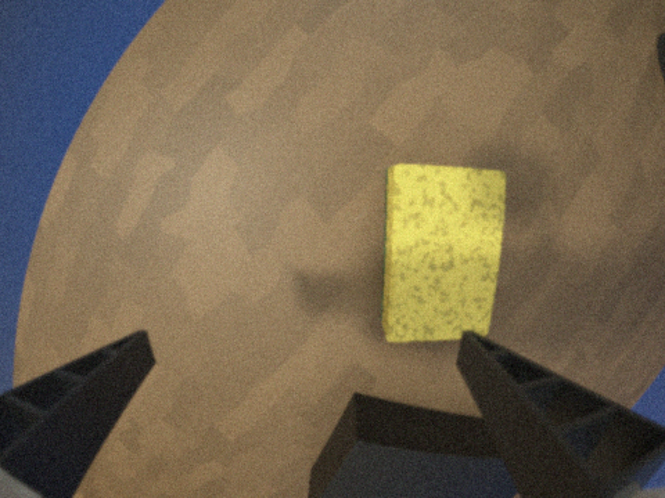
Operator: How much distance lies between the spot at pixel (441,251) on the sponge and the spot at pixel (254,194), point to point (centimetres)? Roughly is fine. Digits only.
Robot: 11
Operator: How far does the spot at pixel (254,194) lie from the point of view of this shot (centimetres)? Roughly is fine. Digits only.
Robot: 17
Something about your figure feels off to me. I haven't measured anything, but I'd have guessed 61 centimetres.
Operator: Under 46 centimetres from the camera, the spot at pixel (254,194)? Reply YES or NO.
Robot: YES
